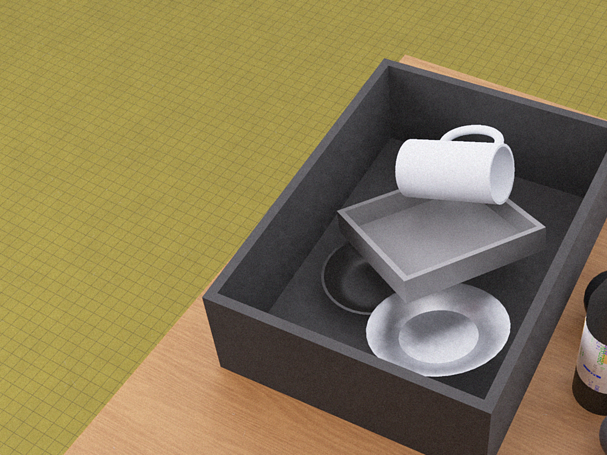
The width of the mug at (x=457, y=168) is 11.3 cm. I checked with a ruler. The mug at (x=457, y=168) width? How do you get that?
Actual span = 11.3 cm (given)
There's nothing to calculate: the width is 11.3 cm.
